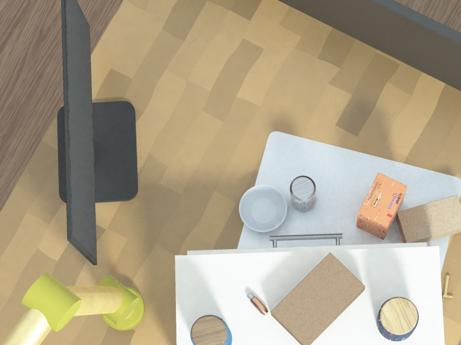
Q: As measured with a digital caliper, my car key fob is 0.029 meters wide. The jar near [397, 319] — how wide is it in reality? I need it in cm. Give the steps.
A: Depth ≈ 277.3 cm
Opposite edges: (378, 312), (416, 325)
Size in the image = sqrt((416 - 378)^2 + (325 - 312)^2) = 40 px
Focal length ≈ 1470 px
Physical size = depth * size in the image / focal length = 277.3 * 40 / 1470 = 7.5 cm
